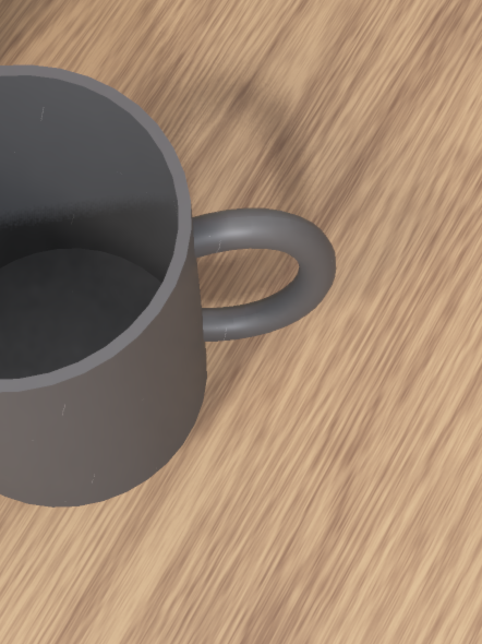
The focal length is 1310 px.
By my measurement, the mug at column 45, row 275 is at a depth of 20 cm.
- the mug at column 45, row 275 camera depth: 20 cm.
